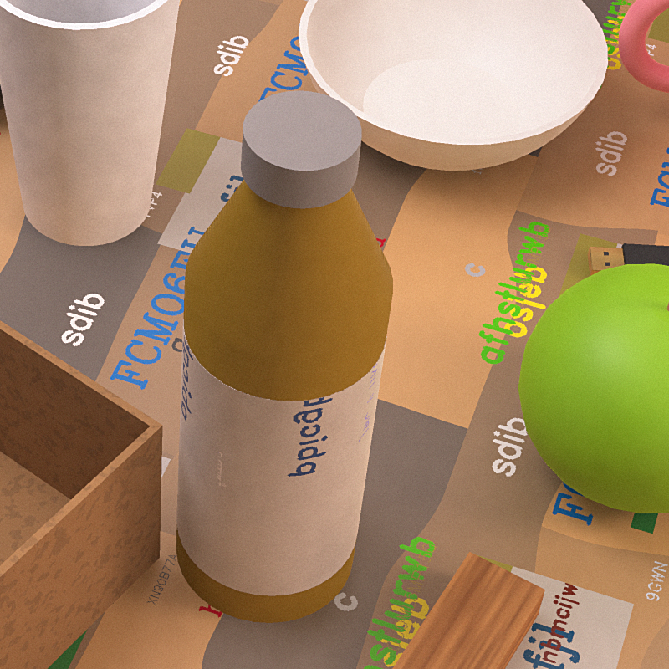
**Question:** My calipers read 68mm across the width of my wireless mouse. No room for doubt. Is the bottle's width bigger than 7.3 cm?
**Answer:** no

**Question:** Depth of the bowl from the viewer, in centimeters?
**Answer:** Its depth is about 77.4 cm.

